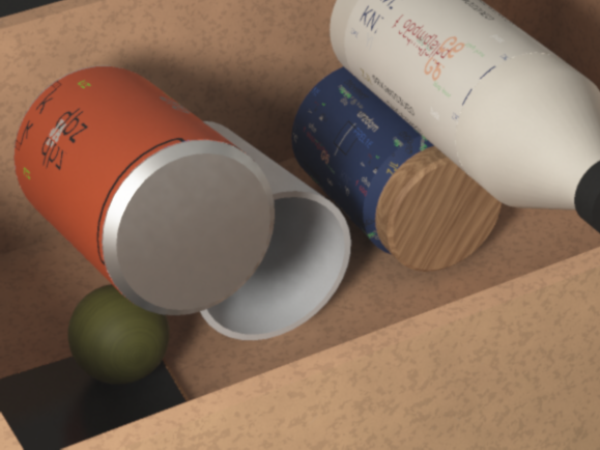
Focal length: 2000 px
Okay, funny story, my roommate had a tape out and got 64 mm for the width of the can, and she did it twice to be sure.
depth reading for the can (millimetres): 690
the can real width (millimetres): 64
